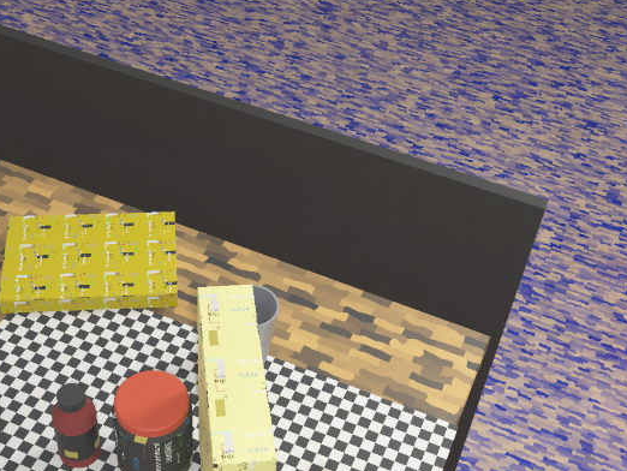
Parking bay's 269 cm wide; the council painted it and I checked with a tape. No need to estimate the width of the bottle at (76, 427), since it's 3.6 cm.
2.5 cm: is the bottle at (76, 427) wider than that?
yes

